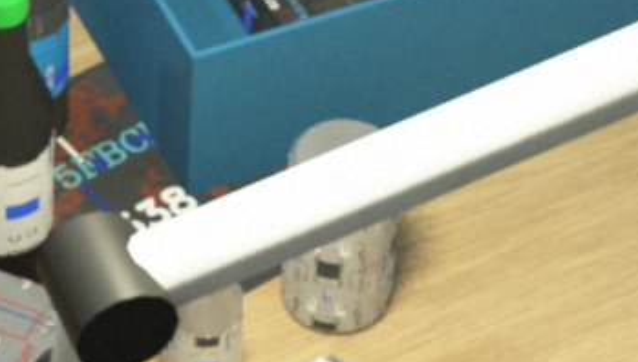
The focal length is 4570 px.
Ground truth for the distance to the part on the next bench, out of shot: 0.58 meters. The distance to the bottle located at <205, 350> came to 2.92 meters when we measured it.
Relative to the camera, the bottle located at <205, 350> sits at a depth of 2.92 meters.
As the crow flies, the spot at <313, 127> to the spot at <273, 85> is 0.1 meters.
